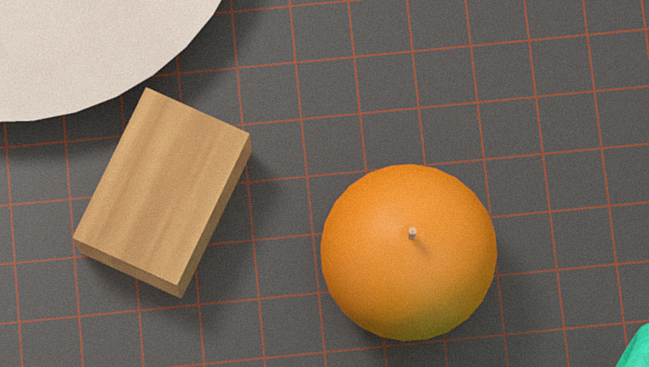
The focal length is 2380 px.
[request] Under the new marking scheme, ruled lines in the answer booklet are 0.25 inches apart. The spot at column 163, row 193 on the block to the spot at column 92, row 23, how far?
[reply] 3 inches
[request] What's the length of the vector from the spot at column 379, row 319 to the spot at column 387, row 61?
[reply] 4.2 inches
